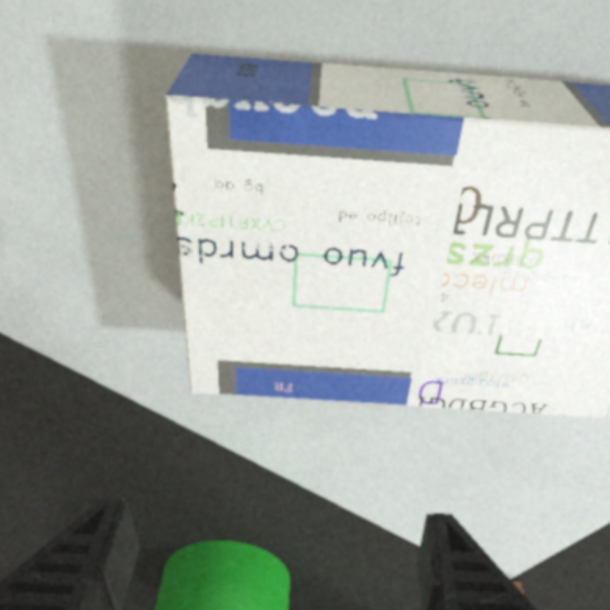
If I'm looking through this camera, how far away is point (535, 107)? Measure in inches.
7.3 inches
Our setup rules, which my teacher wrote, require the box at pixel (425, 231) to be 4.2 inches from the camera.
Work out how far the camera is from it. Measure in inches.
7.6 inches
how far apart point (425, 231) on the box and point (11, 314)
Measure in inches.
6.8 inches
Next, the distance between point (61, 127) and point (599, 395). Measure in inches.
8.1 inches
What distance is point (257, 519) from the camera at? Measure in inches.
13.6 inches
